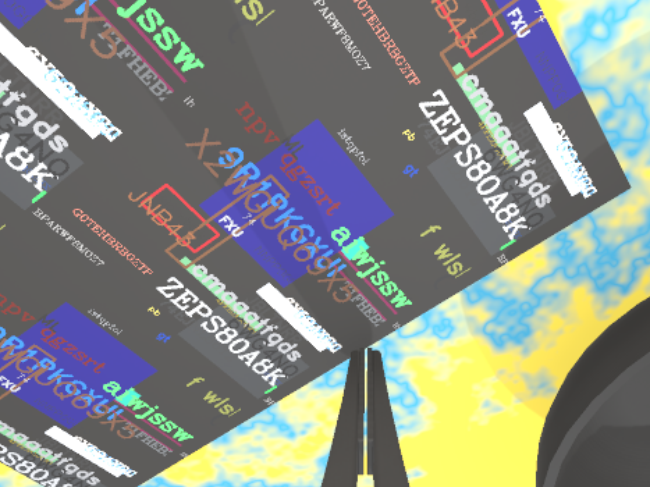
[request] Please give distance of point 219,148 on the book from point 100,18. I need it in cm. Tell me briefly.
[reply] Around 3.1cm.
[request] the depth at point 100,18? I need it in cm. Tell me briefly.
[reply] About 9.8cm.
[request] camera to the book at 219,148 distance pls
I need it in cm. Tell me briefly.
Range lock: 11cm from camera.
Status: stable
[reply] 11cm from the camera.
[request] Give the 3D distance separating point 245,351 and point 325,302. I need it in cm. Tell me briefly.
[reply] Straight line: 2.5cm.
